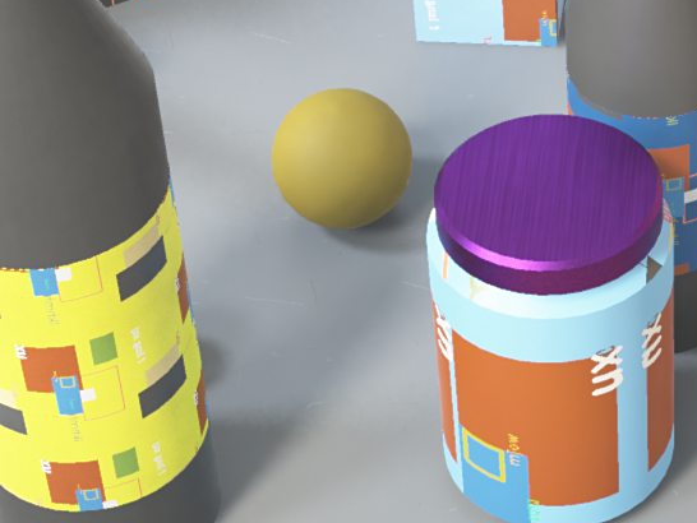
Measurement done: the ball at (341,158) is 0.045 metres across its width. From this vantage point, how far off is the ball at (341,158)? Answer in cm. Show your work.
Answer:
Real size: about 4.5 cm, as given
Endpoints: (292, 207), (391, 108)
Size in the image = sqrt((391 - 292)^2 + (207 - 108)^2) = 140 px
Focal length: about 2810 px
Distance from the camera = focal length * real size / size in the image = 2810 * 4.5 / 140 = 90.3 cm
